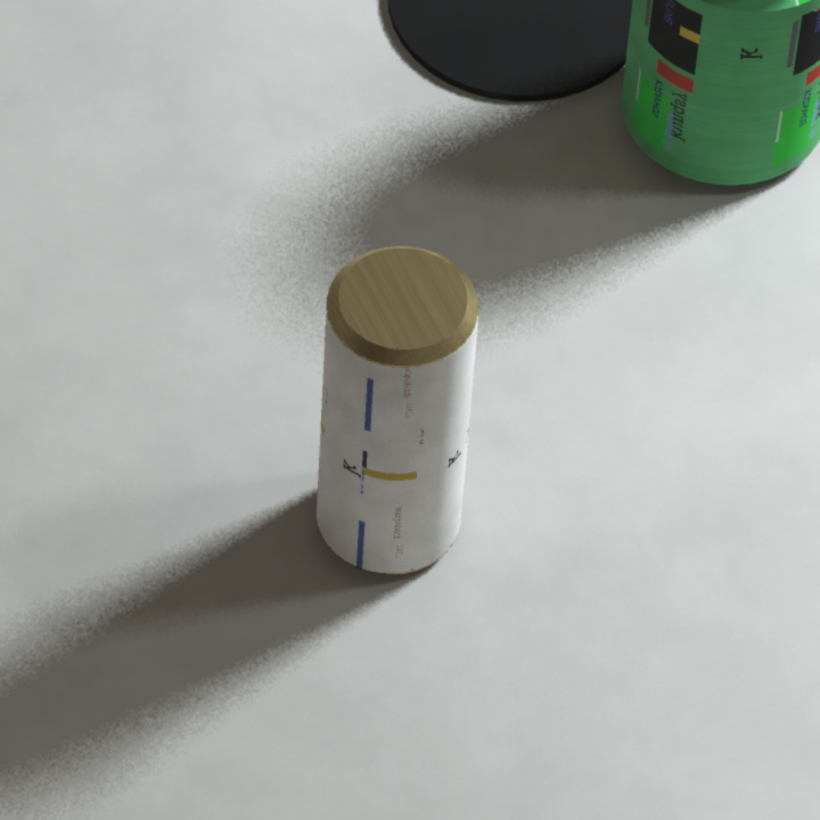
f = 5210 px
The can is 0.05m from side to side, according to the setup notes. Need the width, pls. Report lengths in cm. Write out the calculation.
Physical span = 5.0 cm (your figure)
Answer: 5.0 cm
